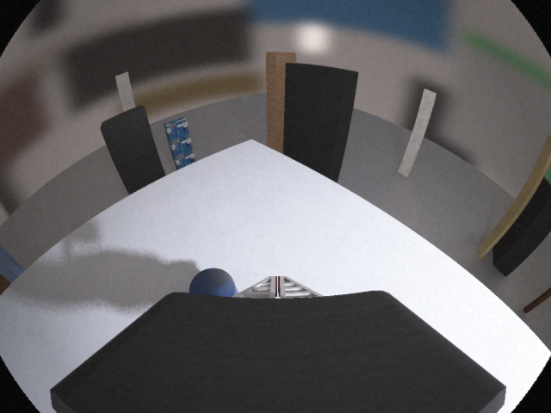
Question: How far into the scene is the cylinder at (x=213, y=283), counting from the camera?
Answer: About 161 mm from the camera.

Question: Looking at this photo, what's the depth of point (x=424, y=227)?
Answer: Maybe 1348 mm.

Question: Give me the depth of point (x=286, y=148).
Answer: That's 1541 mm.

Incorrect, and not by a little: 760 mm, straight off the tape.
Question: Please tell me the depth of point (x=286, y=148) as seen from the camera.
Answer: According to the information above, 760 mm.

